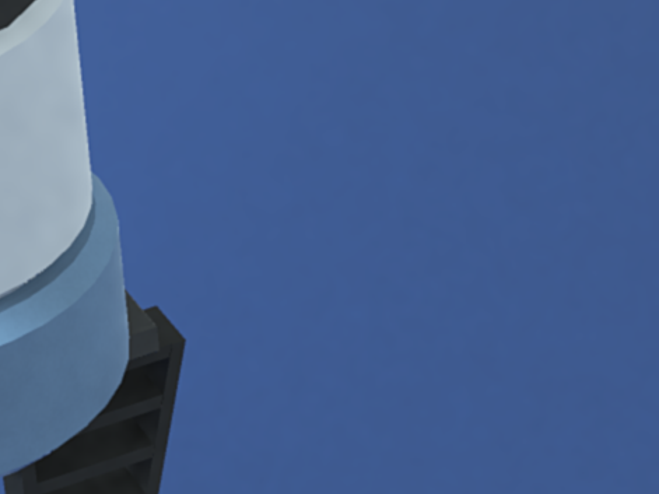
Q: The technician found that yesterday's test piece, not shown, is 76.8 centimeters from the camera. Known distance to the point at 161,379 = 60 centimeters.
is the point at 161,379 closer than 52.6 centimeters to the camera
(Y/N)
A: N
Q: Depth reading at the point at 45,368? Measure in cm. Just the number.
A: 53.3
